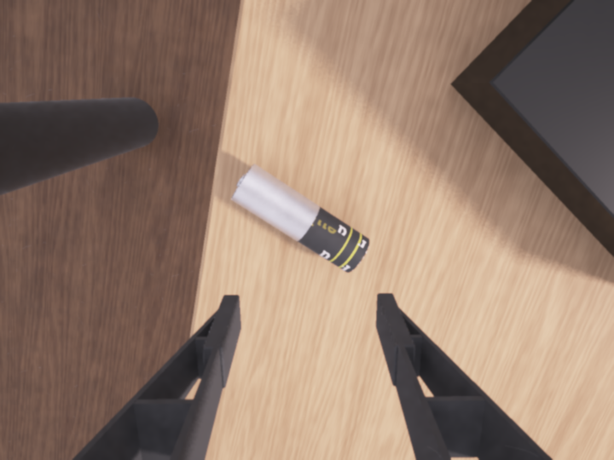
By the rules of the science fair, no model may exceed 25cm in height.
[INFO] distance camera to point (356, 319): 25cm
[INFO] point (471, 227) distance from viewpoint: 24cm
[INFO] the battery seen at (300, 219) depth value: 21cm
